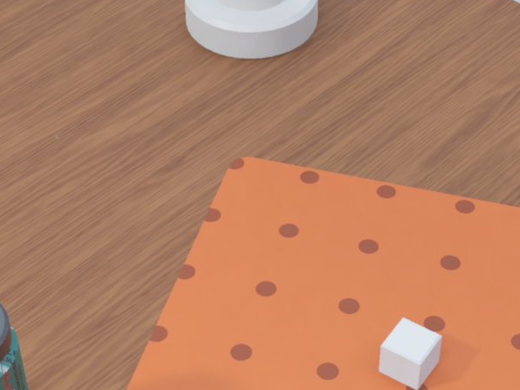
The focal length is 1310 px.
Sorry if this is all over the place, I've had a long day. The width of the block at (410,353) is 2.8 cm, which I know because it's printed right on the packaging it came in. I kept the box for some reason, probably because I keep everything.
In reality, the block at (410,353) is 2.8 cm wide.
